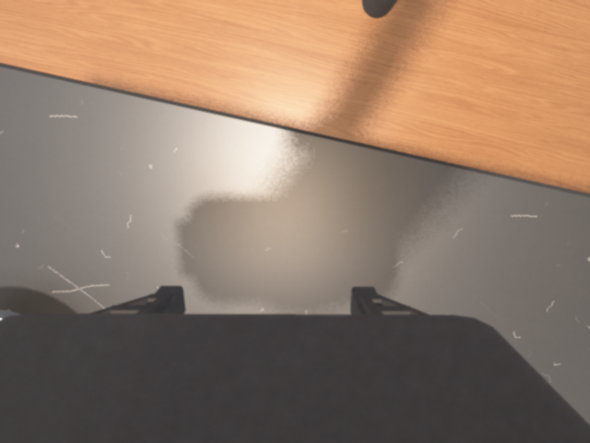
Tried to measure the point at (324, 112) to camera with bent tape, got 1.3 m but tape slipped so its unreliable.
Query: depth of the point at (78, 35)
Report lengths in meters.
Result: 0.925
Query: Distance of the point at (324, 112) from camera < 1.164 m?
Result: yes
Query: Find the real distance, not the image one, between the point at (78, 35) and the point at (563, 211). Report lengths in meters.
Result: 1.215
